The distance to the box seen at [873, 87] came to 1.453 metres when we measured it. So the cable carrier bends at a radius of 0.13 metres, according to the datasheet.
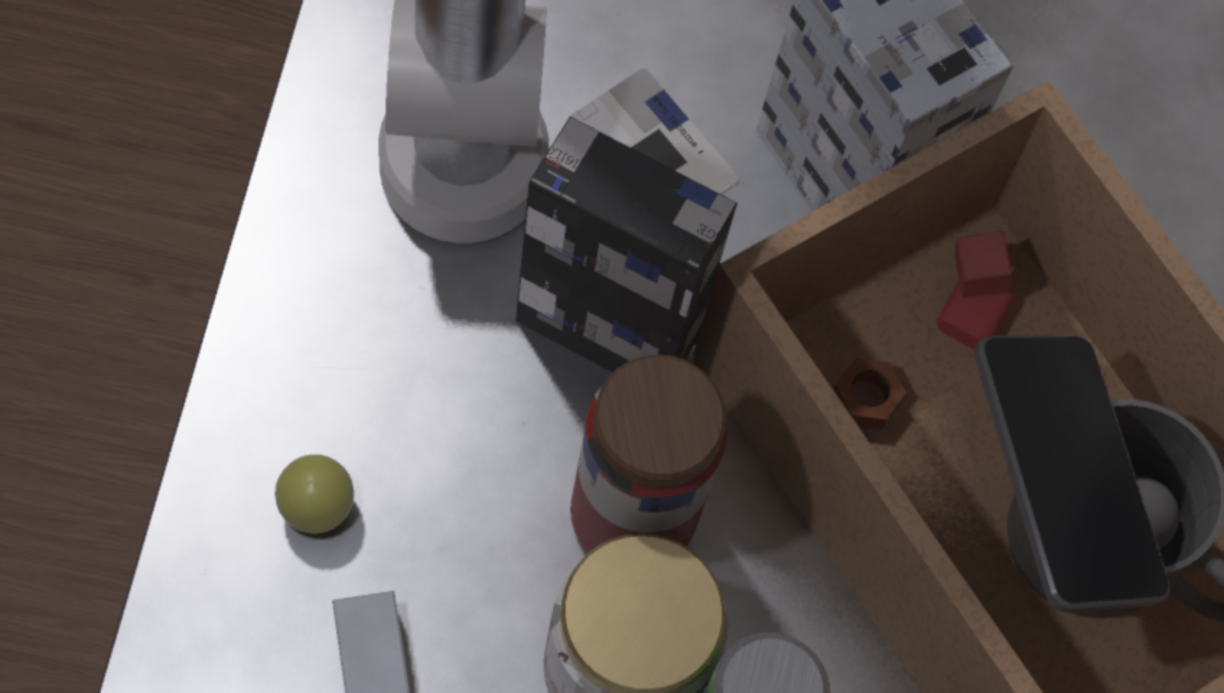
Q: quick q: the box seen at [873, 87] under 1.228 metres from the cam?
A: No
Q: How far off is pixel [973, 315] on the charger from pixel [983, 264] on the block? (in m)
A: Straight-line distance, pixel [983, 264] on the block to pixel [973, 315] on the charger: 0.041 metres.
